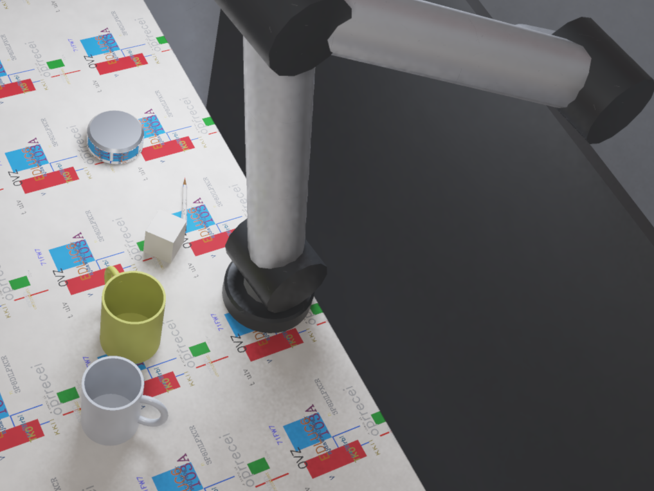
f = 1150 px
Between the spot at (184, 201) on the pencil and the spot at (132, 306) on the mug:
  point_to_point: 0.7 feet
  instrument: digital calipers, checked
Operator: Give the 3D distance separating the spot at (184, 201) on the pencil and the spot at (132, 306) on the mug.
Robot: Straight line: 0.7 feet.
